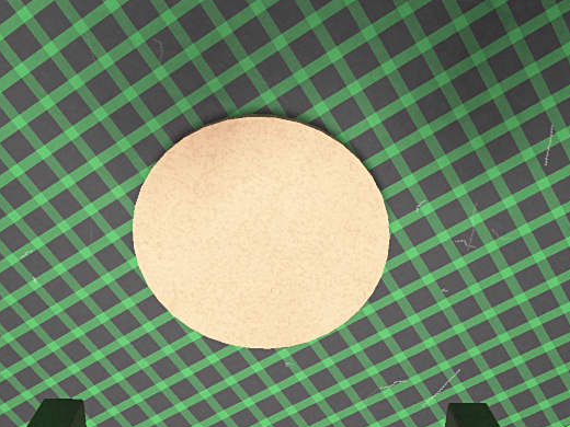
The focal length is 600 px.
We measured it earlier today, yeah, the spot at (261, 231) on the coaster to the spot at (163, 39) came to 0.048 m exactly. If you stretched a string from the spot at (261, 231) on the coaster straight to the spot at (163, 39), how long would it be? 0.048 m
